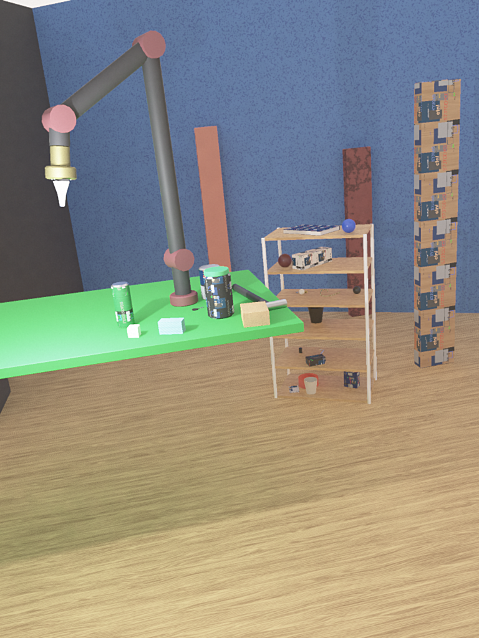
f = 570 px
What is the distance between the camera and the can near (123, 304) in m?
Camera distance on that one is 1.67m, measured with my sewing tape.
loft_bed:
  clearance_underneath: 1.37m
1.67

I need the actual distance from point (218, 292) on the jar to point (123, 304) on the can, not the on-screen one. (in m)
0.28

